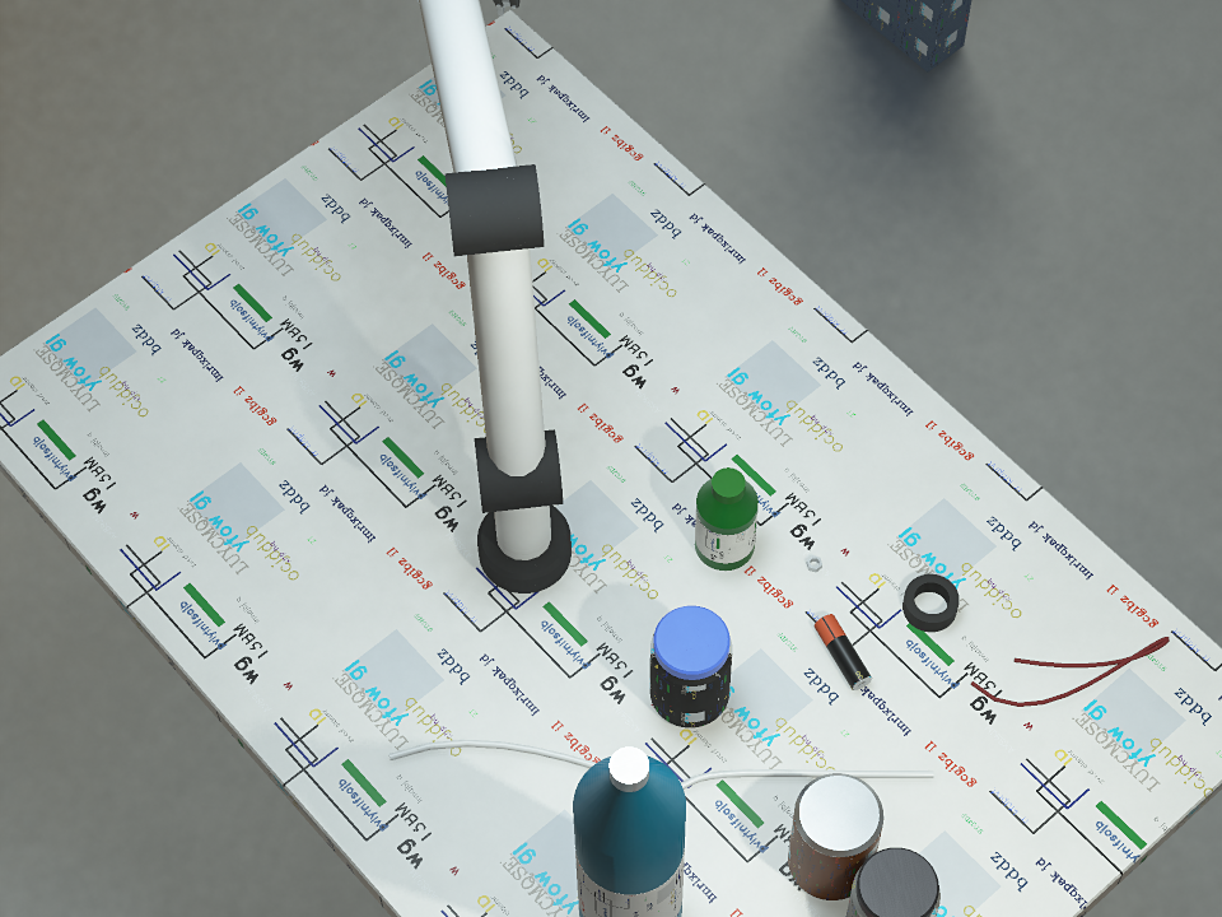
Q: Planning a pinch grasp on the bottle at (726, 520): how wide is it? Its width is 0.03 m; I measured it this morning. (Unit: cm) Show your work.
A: Actual size = 3.0 cm (from the question)
There's nothing to calculate: the width is 3.0 cm.
